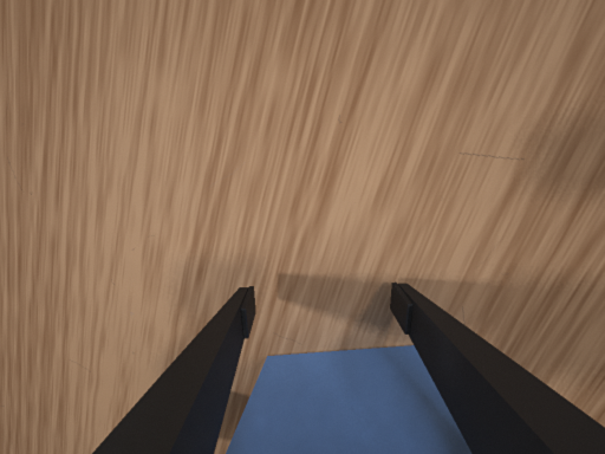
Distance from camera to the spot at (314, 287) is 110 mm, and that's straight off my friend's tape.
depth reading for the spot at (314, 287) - 110 mm.
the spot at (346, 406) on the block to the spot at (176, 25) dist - 152 mm.
